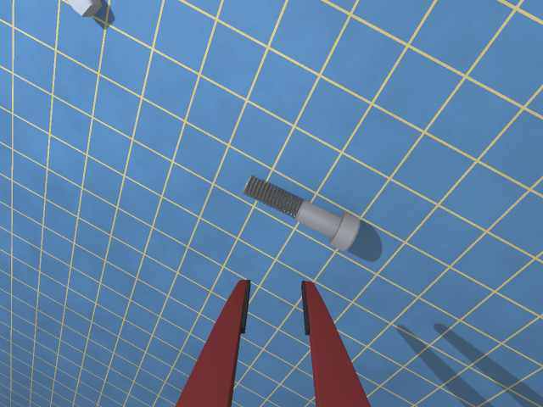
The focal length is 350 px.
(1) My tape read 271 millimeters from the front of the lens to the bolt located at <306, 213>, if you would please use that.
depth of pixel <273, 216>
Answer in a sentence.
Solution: The camera is separated from pixel <273, 216> by 307 millimeters.
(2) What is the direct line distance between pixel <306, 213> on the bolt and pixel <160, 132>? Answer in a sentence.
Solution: Measured point to point, pixel <306, 213> on the bolt and pixel <160, 132> are 141 millimeters apart.
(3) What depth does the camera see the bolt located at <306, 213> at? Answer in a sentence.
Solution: Relative to the camera, the bolt located at <306, 213> sits at a depth of 271 millimeters.
